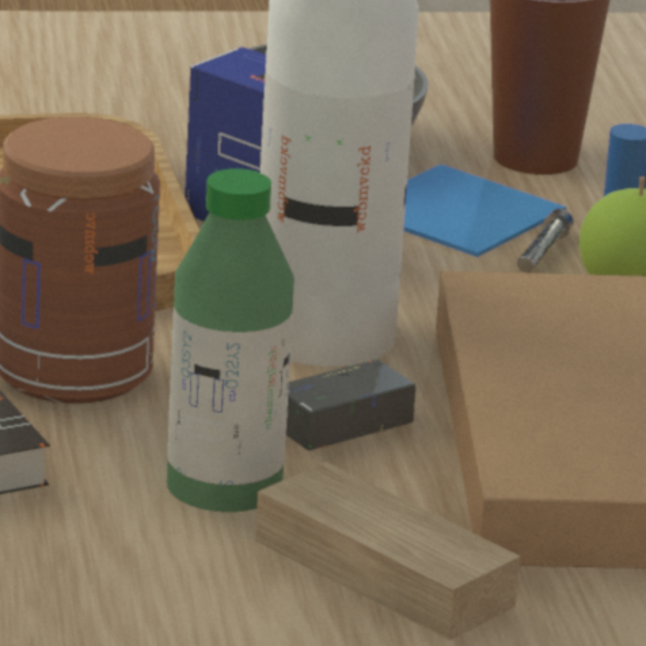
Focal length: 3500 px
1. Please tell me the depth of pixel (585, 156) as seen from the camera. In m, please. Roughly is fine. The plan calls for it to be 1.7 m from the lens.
2.1 m
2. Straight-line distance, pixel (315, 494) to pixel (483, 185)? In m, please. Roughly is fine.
0.4 m
